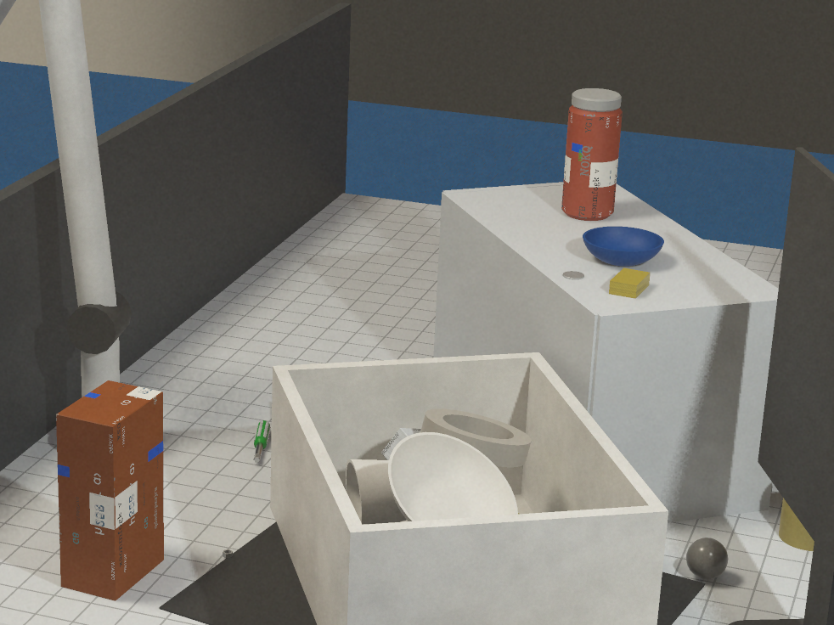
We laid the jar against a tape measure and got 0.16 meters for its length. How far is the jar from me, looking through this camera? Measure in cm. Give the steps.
True size ≈ 16.0 cm (from the question)
Endpoints: (587, 220), (597, 88)
Size in pixels = √((597 − 587)² + (220 − 88)²) = 132 px
Focal length ≈ 1950 px
Distance from the camera = focal length × true size / size in pixels = 1950 × 16.0 / 132 = 236.4 cm
